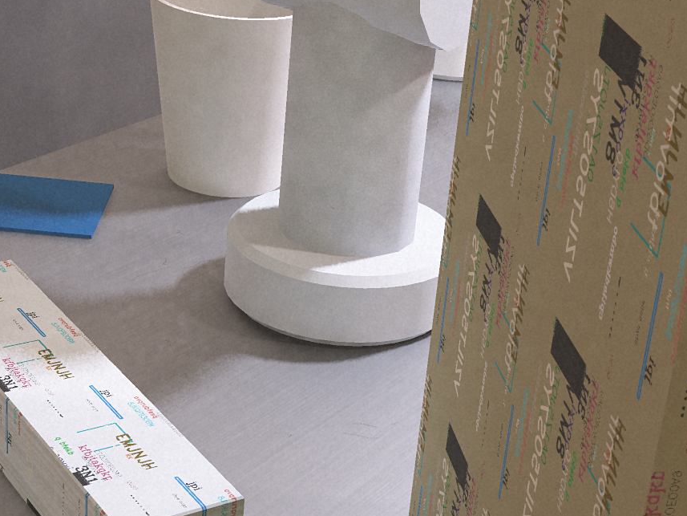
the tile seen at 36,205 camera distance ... 31.8 in
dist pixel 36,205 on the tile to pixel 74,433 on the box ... 10.9 in
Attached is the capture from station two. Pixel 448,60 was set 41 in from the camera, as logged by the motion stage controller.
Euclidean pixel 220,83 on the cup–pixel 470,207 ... 13 in
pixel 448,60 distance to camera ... 41 in
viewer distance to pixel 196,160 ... 32.7 in
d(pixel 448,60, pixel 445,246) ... 20.8 in
